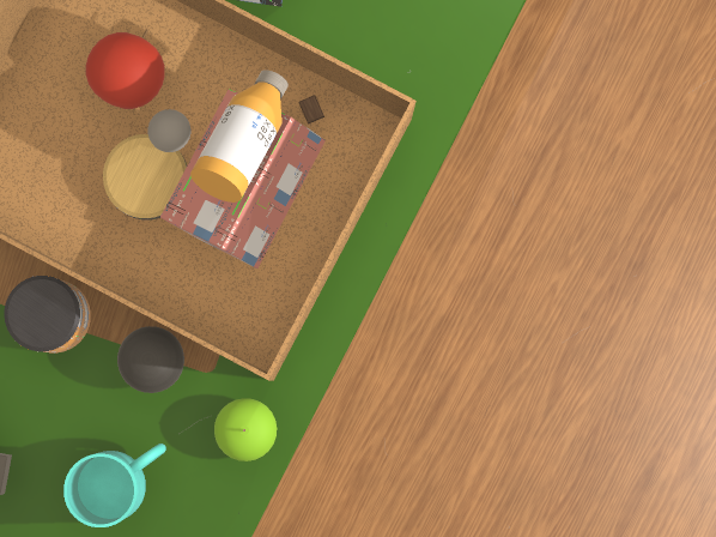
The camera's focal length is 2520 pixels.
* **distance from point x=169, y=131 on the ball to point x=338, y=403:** 80 cm
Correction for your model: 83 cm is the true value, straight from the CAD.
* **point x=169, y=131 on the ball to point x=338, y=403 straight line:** 83 cm
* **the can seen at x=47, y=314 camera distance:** 253 cm
